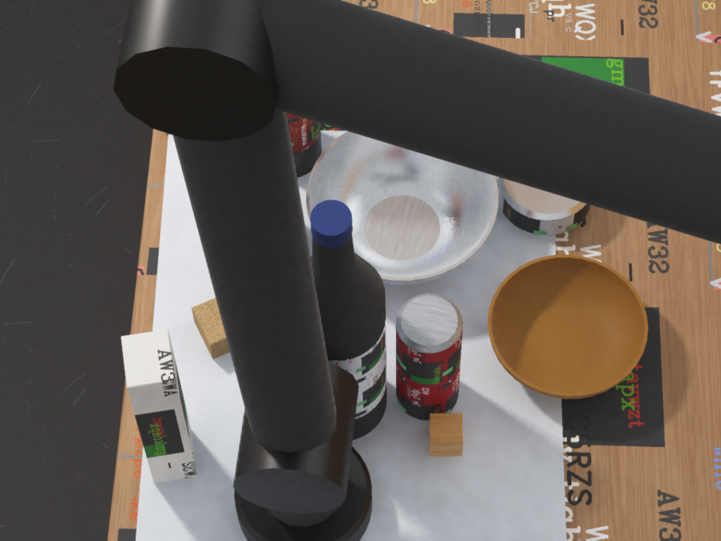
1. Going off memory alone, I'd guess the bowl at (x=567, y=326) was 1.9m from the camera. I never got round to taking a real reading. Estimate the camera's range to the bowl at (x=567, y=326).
about 1.6m
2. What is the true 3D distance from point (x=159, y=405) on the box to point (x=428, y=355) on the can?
about 0.2m
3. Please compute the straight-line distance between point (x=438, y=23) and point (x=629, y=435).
about 0.5m
